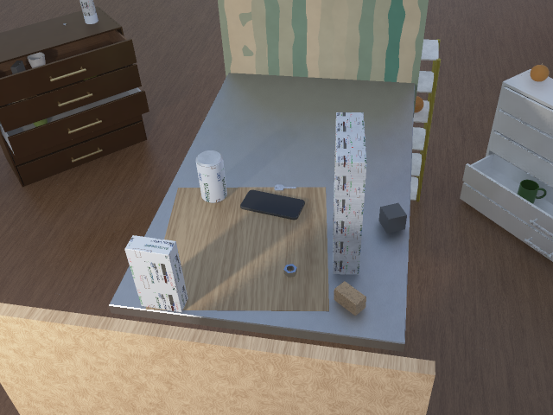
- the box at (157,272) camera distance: 1.172 m
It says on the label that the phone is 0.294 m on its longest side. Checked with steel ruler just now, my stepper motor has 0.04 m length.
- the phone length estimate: 0.294 m
